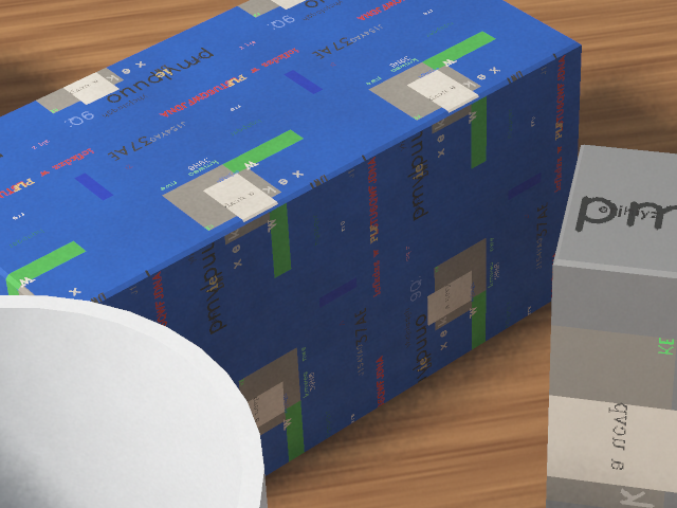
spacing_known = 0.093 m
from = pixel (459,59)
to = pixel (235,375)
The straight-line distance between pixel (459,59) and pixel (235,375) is 0.093 m.
